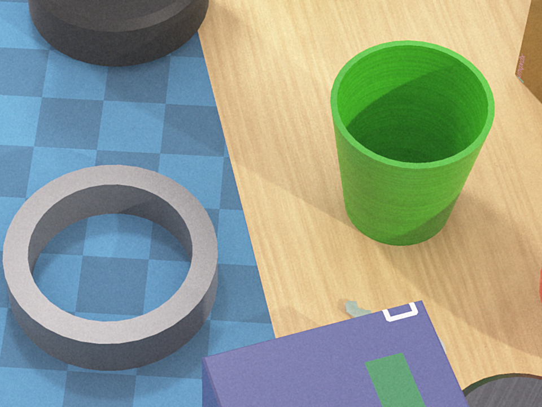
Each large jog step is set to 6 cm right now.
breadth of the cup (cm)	7
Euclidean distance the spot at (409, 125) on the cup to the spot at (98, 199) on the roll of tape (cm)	15
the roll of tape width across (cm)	10
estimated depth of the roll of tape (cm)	83
